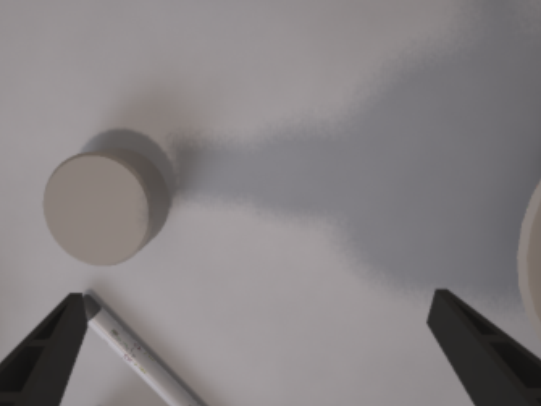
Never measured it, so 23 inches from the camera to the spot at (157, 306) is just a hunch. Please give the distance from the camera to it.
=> 8 inches from the camera.
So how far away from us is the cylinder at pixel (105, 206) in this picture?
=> The depth is 6 inches.
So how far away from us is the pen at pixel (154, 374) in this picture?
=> Looks like 8 inches.
